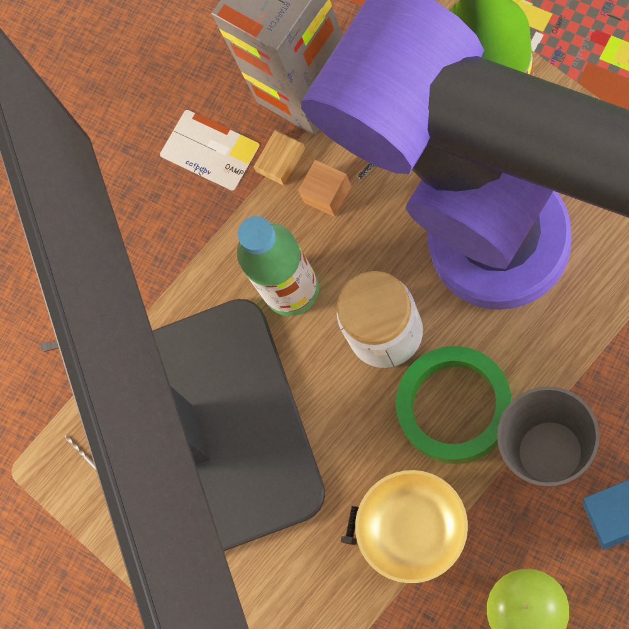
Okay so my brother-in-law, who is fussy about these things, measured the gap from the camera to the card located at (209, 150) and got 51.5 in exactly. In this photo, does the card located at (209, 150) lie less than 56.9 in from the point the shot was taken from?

Yes

